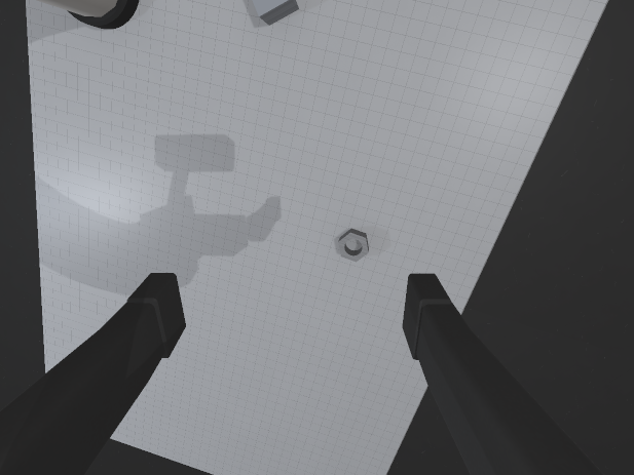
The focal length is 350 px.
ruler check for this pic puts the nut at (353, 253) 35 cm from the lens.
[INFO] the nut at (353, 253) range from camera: 35 cm
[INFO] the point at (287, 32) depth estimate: 30 cm
